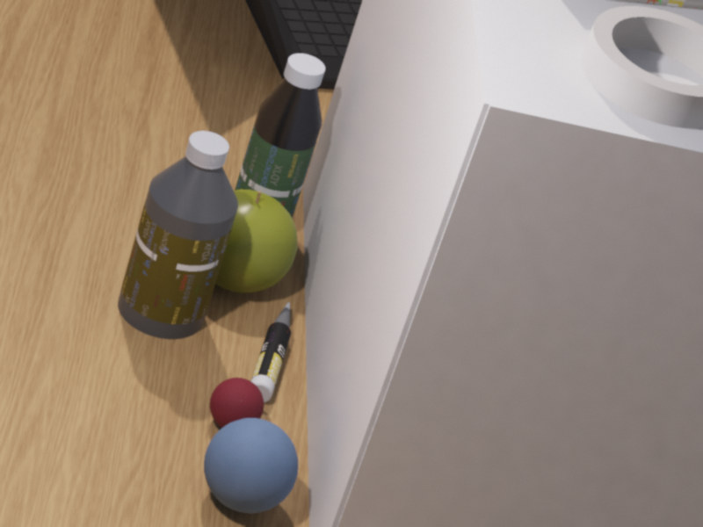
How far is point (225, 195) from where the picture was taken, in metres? 1.9 m
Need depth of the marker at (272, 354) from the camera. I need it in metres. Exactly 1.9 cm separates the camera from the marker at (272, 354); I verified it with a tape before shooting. I think there's been a mix-up: it looks like 1.9 m, not 1.9 cm.
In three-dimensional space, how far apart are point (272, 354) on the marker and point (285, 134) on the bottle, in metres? 0.2 m
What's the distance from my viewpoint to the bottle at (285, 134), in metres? 2 m
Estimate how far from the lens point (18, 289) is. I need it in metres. 1.9 m
